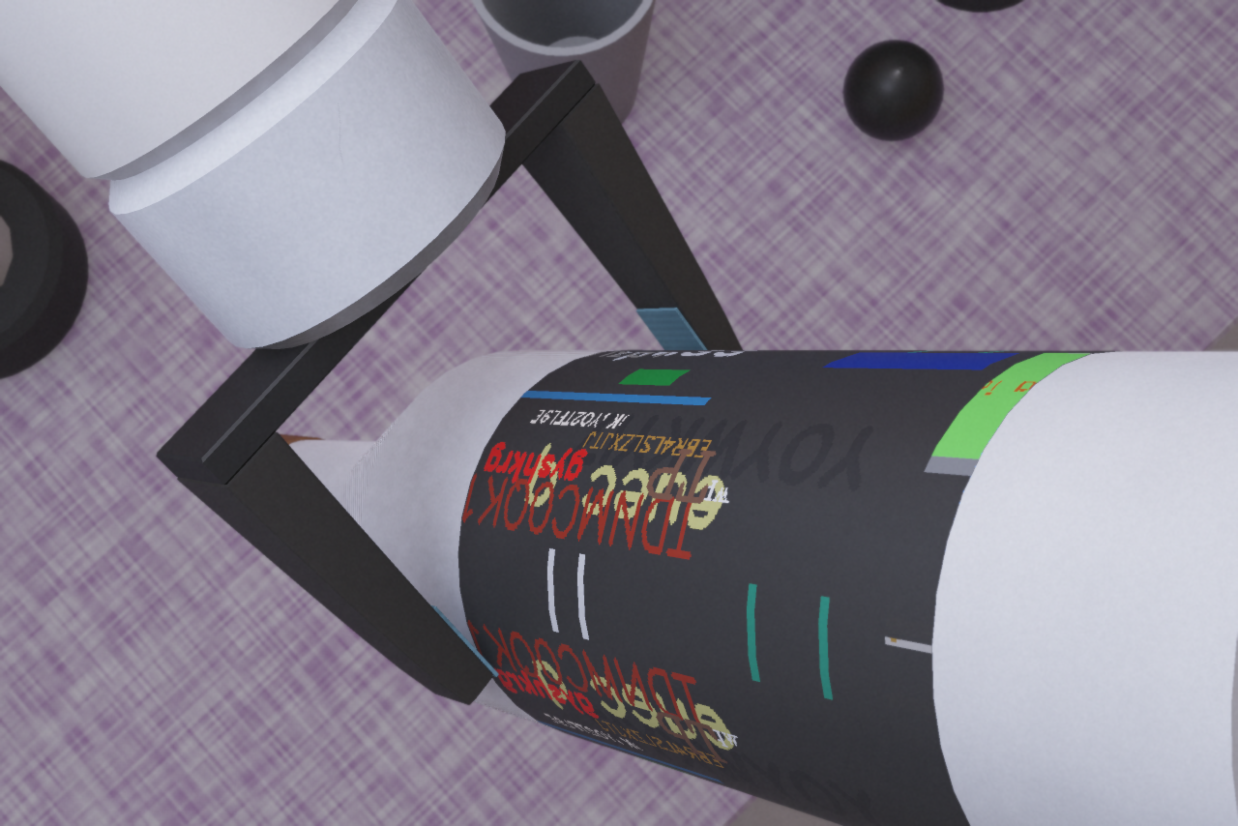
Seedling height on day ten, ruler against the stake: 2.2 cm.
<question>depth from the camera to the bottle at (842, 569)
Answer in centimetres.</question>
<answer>20.5 centimeters.</answer>
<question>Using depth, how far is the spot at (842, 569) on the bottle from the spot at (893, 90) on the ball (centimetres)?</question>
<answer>42.1 centimeters.</answer>
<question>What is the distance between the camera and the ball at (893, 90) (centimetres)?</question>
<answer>59.2 centimeters.</answer>
